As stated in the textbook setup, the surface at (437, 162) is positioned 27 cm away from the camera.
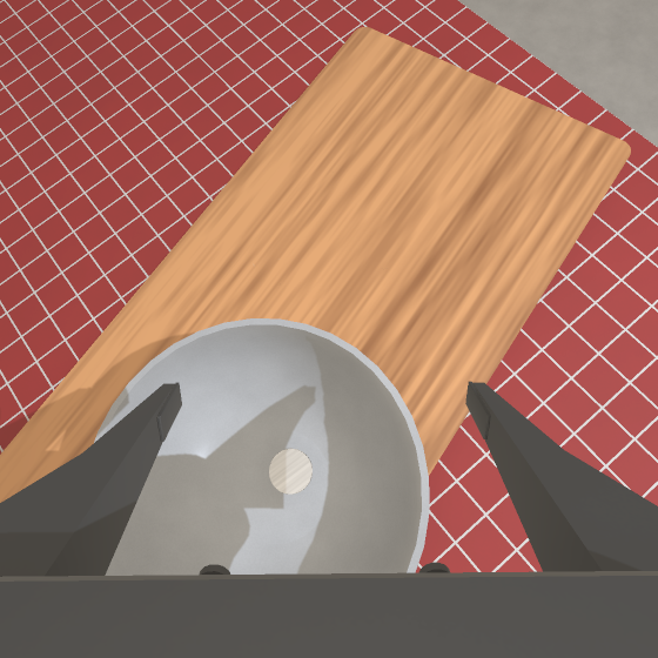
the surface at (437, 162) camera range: 27 cm
